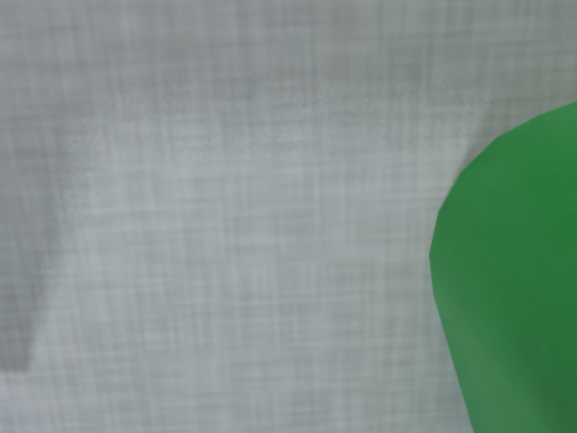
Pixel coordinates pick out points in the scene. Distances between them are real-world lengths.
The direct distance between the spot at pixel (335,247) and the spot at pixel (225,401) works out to 3.6 cm.
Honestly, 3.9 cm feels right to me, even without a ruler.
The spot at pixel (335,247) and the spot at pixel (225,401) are 3.6 cm apart.
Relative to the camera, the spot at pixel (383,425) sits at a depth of 9.3 cm.
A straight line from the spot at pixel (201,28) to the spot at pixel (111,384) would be 6.4 cm long.
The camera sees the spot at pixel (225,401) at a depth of 9 cm.
